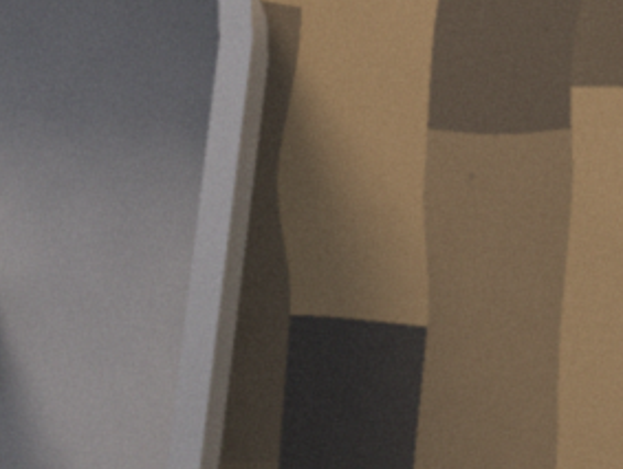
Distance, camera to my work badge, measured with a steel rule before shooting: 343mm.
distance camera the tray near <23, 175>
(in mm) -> 260mm
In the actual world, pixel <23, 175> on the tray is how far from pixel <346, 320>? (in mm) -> 77mm
